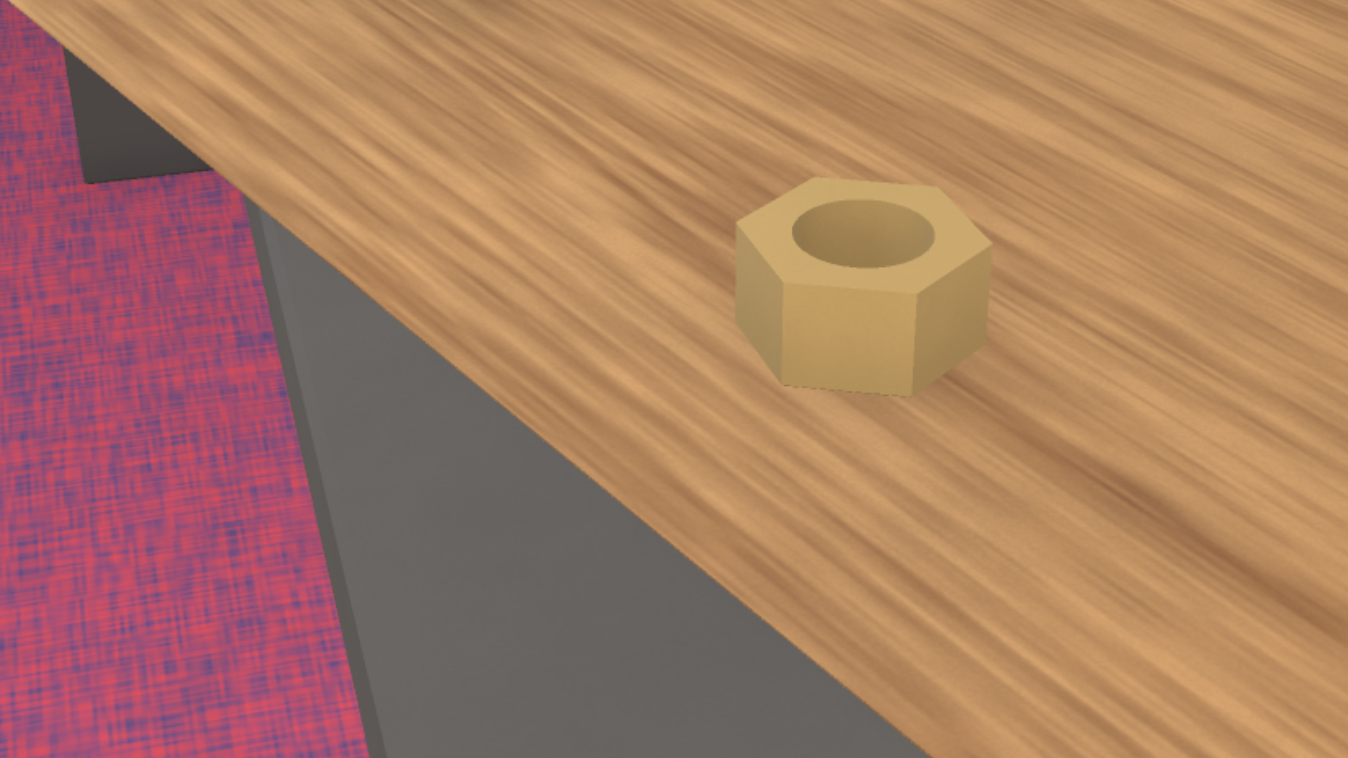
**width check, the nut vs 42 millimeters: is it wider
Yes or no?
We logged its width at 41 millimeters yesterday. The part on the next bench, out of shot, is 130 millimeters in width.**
no

